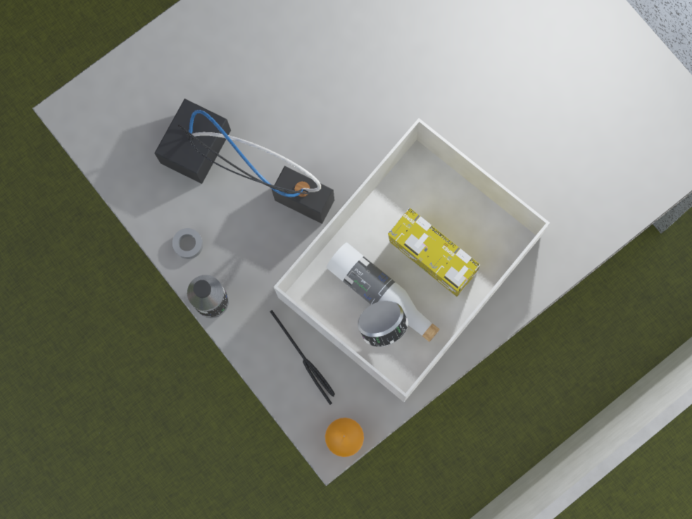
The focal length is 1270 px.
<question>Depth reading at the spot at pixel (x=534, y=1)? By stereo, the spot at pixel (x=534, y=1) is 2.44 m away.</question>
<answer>2.44 m</answer>
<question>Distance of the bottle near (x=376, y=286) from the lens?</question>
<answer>2.28 m</answer>
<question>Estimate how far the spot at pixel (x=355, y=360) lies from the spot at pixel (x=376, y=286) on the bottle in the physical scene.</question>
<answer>0.14 m</answer>
